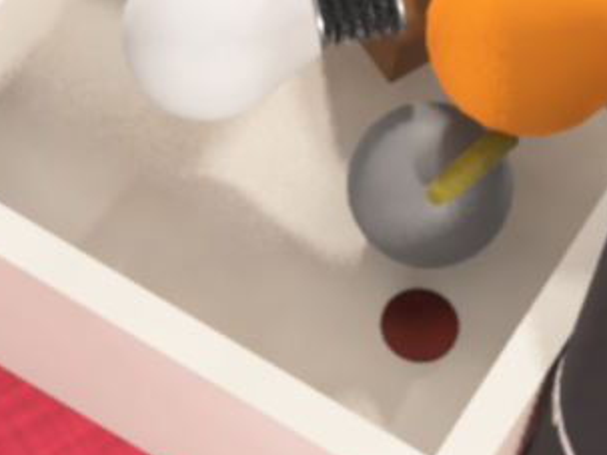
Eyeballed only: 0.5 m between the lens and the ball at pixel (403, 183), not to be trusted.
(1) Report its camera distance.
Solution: I'd estimate 1.34 m.
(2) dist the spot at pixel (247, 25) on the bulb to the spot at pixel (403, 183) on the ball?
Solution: Just about 0.06 m.
